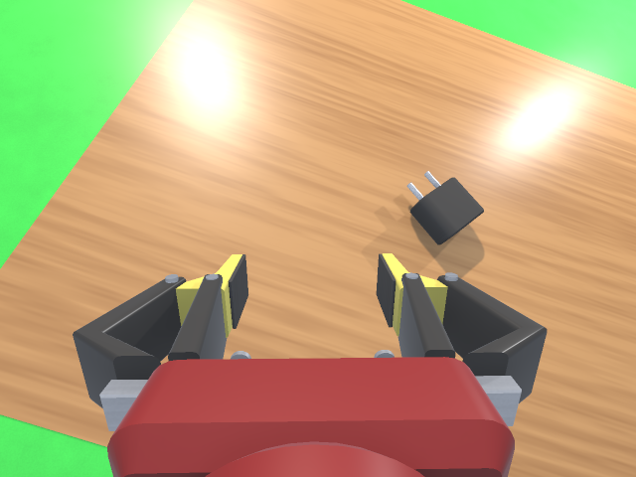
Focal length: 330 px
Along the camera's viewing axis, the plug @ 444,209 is 232 millimeters out.
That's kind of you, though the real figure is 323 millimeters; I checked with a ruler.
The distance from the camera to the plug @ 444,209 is 323 millimeters.
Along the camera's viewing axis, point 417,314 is 141 millimeters out.
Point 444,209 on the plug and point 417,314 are 208 millimeters apart.
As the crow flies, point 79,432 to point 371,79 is 450 millimeters.
